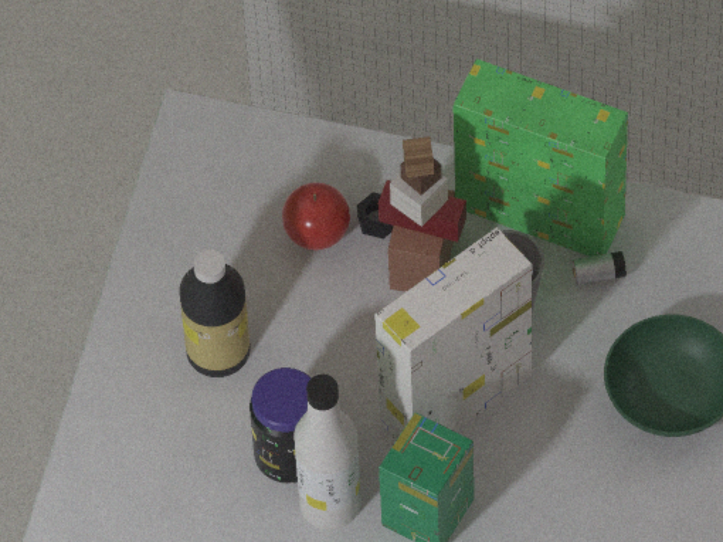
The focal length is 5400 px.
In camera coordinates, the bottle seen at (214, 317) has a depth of 5.2 meters.
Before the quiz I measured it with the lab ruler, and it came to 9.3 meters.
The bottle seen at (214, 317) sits 9.3 meters from the camera.
